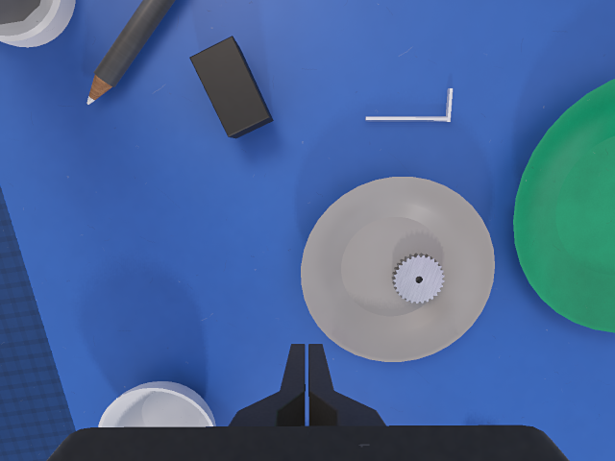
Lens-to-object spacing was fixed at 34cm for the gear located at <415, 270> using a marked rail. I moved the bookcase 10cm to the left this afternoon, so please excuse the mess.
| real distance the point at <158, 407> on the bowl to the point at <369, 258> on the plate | 25cm |
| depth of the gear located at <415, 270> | 34cm |
